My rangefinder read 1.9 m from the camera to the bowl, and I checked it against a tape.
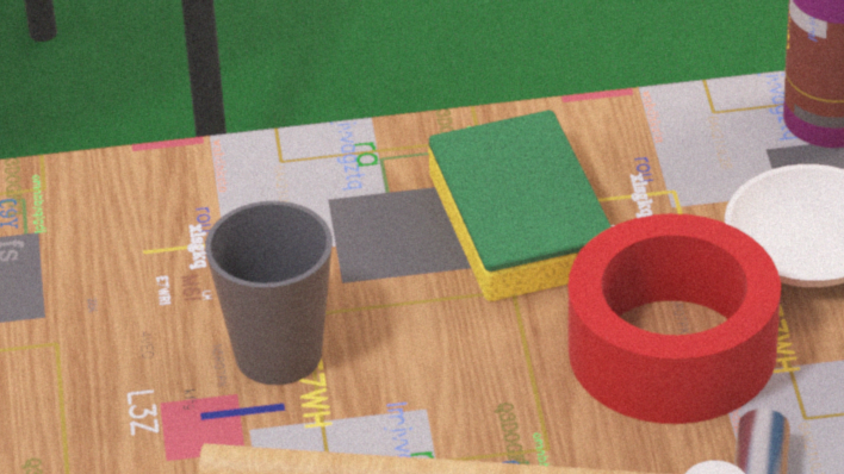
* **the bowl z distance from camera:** 1.9 m
